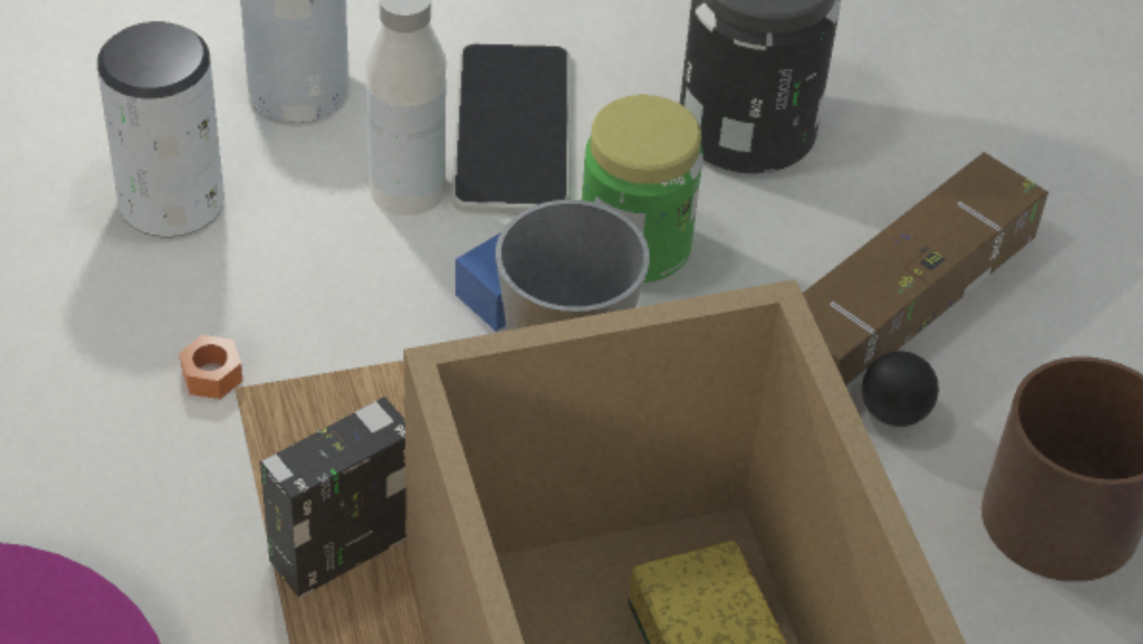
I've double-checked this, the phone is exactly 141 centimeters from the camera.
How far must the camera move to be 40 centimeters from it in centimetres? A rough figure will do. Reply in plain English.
It works out to 101 centimeters.

